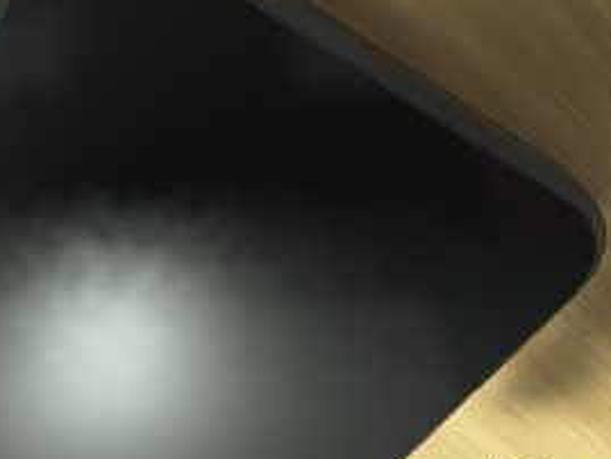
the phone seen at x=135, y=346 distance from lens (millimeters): 104
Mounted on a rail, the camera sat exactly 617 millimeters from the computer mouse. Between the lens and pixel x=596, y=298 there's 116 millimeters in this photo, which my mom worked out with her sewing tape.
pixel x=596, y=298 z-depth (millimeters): 116
